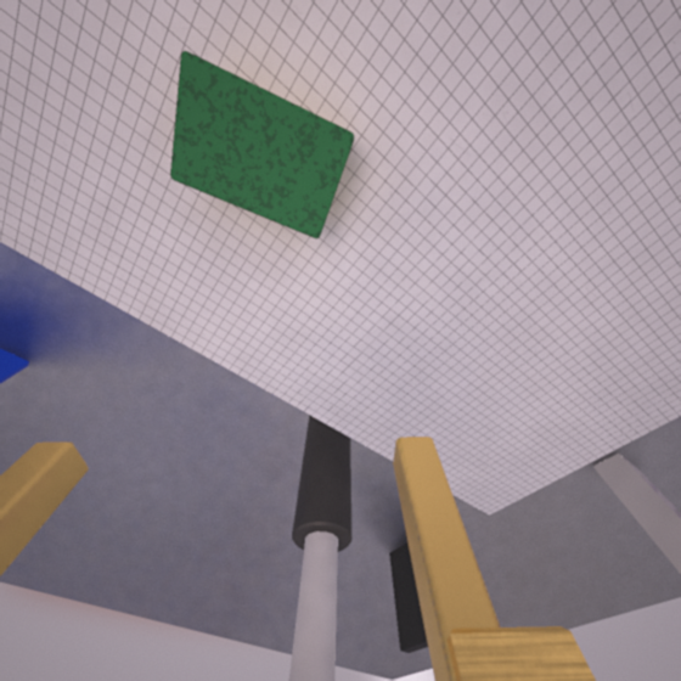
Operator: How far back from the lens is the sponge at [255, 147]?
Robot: 6.7 inches
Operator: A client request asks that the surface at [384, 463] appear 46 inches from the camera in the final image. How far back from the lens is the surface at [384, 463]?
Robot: 69.8 inches
